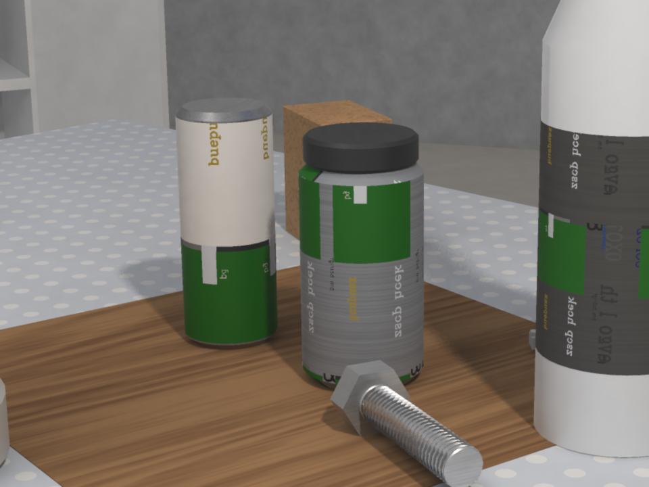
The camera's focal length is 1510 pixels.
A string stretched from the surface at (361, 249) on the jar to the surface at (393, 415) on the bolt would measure 3.8 inches.
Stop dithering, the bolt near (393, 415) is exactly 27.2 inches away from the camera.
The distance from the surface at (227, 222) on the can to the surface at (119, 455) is 6.5 inches.
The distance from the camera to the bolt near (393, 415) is 27.2 inches.
